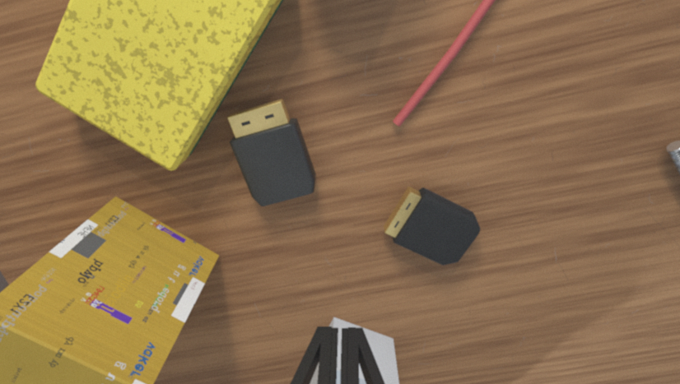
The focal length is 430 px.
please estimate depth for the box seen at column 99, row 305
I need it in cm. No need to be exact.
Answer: About 17 centimetres from the camera.
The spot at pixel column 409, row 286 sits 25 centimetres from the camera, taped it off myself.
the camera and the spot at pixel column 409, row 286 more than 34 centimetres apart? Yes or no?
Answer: no
